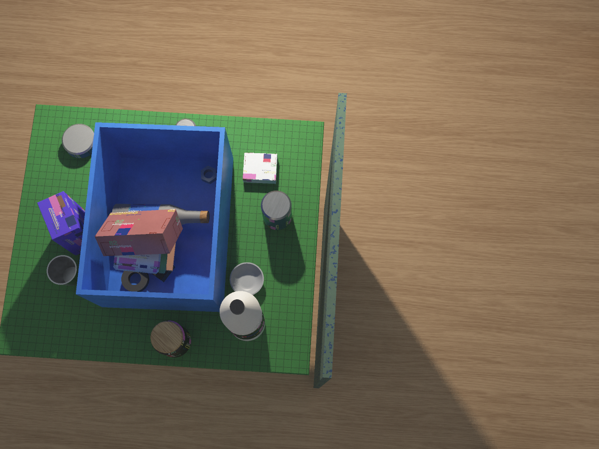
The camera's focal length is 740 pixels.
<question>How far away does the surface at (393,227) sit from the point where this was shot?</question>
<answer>Around 9.2 feet</answer>
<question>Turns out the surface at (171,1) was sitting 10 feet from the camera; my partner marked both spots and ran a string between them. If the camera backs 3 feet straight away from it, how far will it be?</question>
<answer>13 feet</answer>
